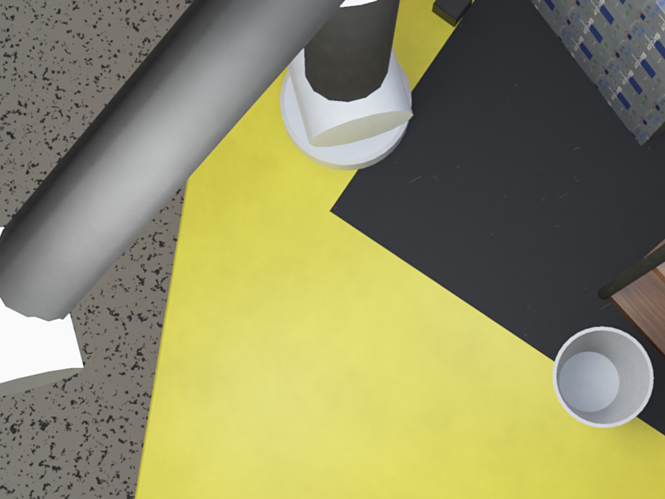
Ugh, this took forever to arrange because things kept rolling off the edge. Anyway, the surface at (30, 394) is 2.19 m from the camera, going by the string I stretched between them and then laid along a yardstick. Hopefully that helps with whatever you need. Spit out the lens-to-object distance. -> It's 2.19 m away.
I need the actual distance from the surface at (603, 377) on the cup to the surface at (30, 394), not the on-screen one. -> I get 1.05 m.
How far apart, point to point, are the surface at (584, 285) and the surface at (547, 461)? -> 0.17 m
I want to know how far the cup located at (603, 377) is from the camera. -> Depth: 1.4 m.
